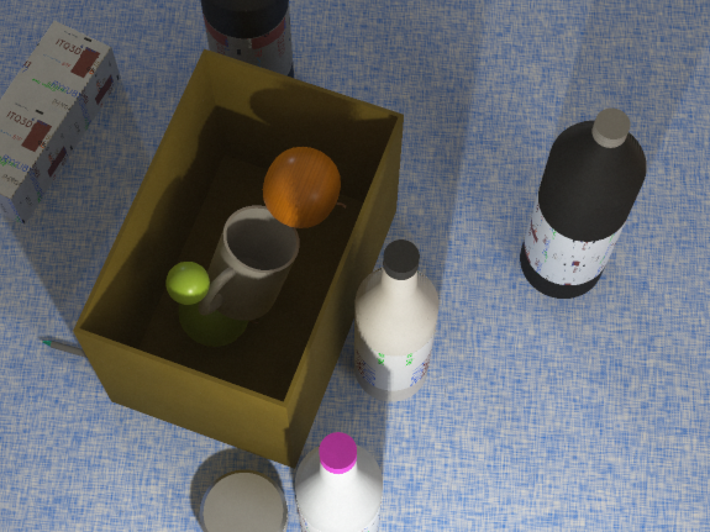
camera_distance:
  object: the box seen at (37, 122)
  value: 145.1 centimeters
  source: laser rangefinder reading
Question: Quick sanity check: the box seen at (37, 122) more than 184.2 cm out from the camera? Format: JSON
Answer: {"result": false}

